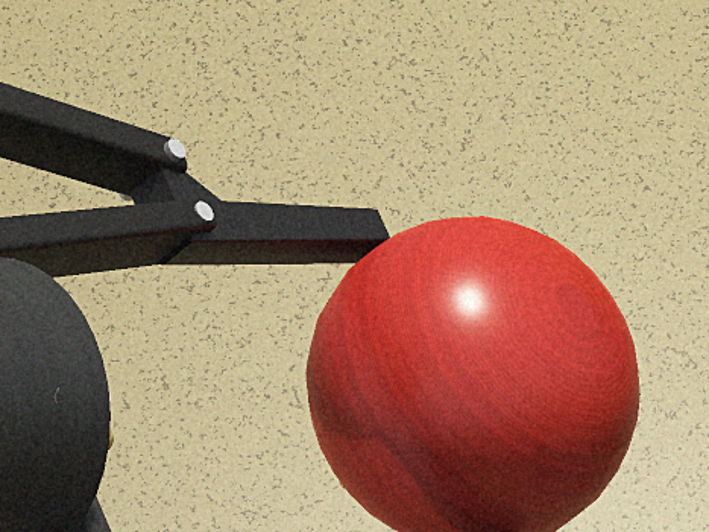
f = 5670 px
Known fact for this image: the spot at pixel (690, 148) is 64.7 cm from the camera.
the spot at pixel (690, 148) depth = 64.7 cm
